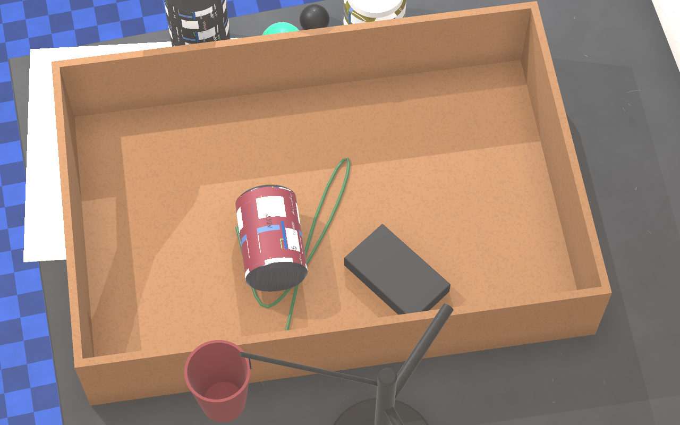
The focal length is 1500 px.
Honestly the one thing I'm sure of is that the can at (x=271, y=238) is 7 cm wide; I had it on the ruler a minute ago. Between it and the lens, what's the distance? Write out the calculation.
True size = 7.0 cm (your figure)
Edge pixels: (240, 242), (301, 233)
Size in the image = sqrt((301 - 240)^2 + (242 - 233)^2) = 62 px
Distance = focal length * true size / size in the image = 1500 * 7.0 / 62 = 169.4 cm
